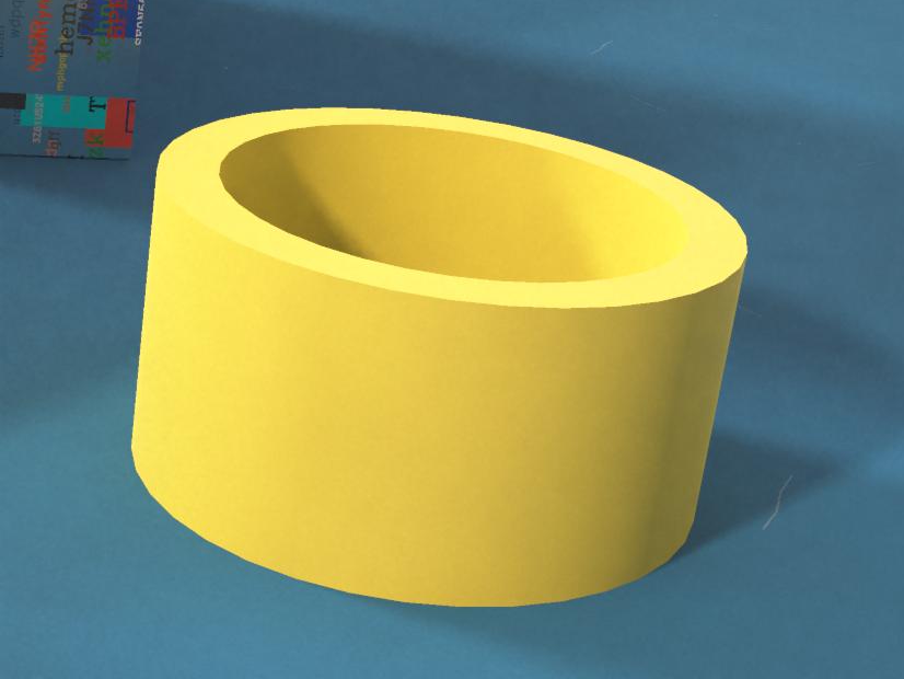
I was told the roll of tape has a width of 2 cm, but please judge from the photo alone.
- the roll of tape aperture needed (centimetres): 9
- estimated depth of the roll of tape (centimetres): 28
